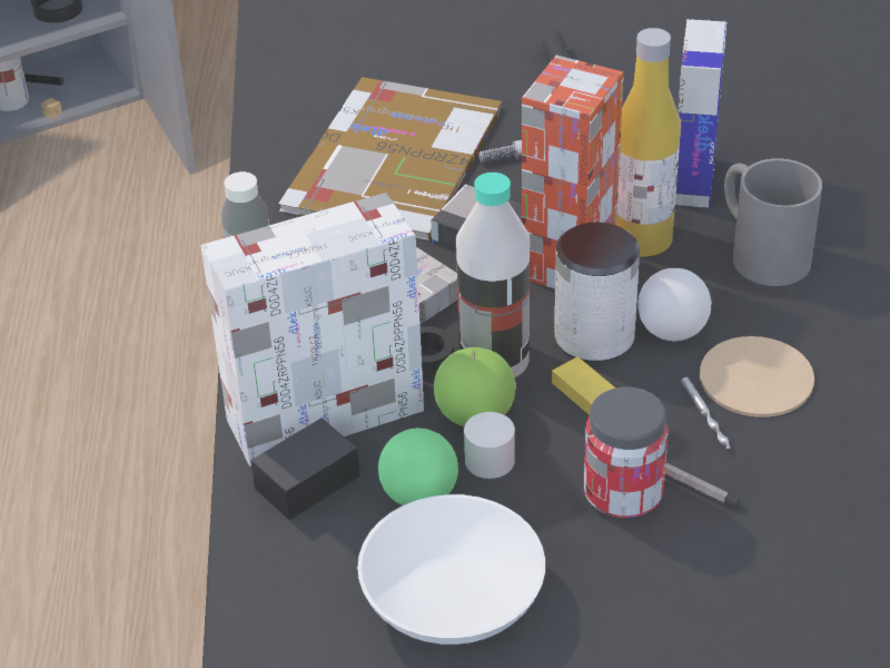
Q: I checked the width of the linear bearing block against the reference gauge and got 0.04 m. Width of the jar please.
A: 0.06 m, roughly.
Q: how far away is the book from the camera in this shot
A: Estimated at 1.88 m.
